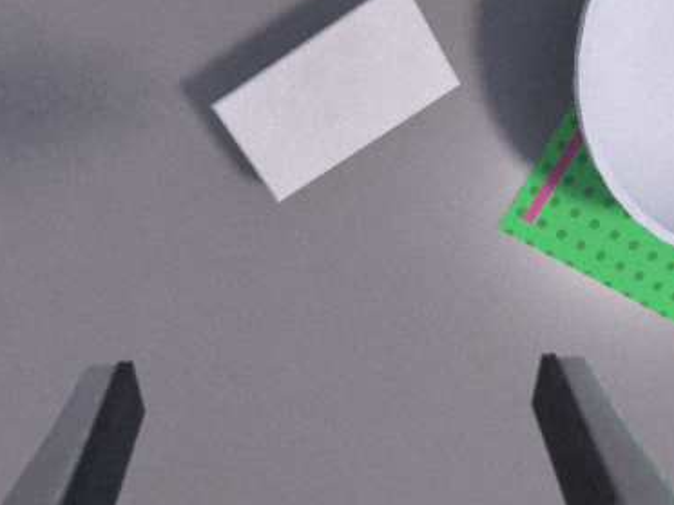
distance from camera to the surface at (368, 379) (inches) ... 10
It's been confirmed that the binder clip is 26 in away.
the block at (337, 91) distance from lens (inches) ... 8
